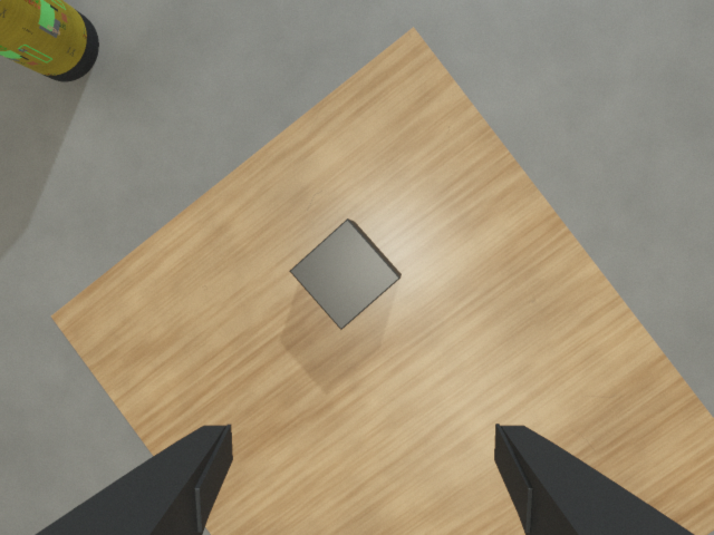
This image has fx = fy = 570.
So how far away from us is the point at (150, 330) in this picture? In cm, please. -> Close to 39 cm.
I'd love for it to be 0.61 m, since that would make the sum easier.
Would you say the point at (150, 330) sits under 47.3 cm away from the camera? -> yes
